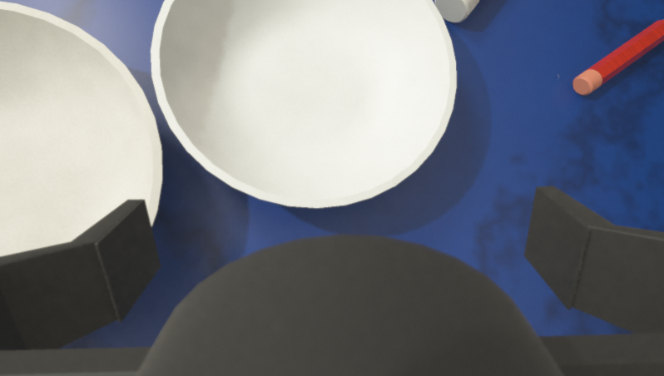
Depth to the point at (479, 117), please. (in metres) 0.199 m
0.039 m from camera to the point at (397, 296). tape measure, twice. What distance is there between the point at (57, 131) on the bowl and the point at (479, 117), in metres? 0.191 m
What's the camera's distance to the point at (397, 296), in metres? 0.039 m
